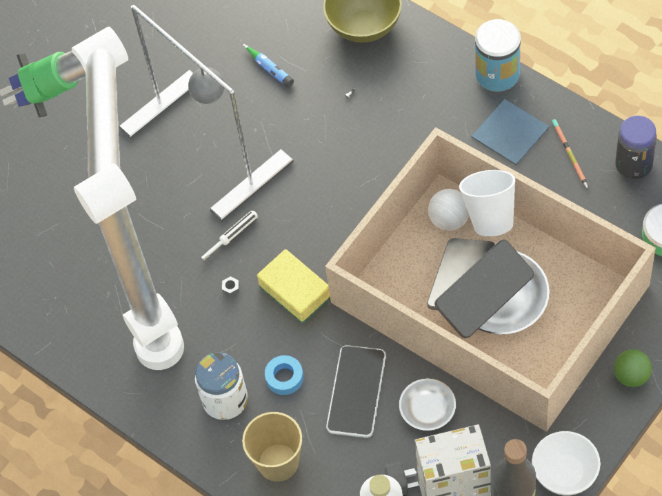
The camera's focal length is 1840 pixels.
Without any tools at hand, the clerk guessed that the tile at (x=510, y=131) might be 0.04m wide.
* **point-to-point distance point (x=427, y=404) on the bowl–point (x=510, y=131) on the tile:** 0.51m.
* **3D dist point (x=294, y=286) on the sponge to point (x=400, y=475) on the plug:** 0.36m.
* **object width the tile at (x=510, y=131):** 0.09m.
